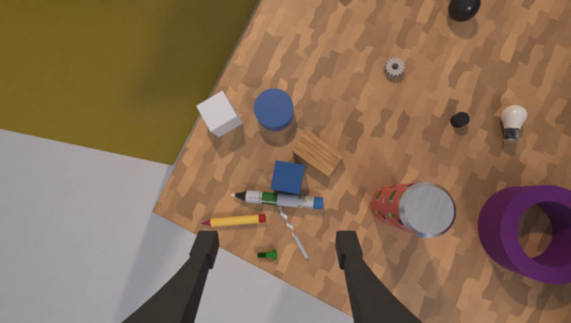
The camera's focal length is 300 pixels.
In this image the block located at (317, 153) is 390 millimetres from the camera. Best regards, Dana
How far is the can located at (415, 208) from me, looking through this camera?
272 millimetres
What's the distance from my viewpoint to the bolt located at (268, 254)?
392 millimetres
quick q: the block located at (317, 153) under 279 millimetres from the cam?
No
